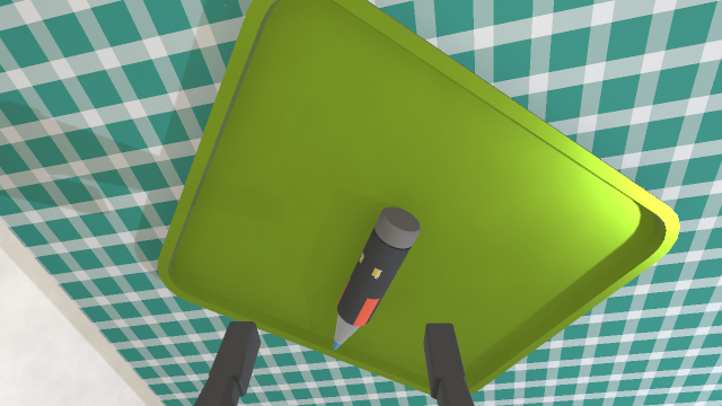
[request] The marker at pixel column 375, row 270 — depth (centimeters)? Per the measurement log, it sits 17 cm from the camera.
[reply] 17 cm.
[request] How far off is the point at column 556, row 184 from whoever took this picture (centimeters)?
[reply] 16.5 cm.
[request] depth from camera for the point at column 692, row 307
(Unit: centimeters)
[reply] 20.8 cm.
